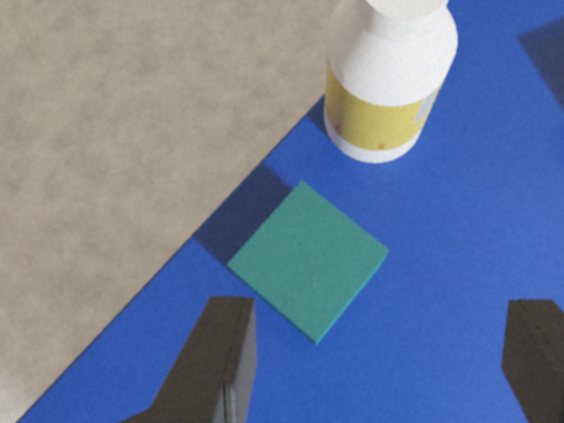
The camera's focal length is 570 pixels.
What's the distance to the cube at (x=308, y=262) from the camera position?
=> The cube at (x=308, y=262) is at a depth of 216 millimetres.
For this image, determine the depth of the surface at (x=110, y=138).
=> Seen from the camera, the surface at (x=110, y=138) lies at a depth of 1220 millimetres.
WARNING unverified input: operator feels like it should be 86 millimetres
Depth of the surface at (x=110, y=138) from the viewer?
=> The surface at (x=110, y=138) has a depth from the camera of 1220 millimetres.
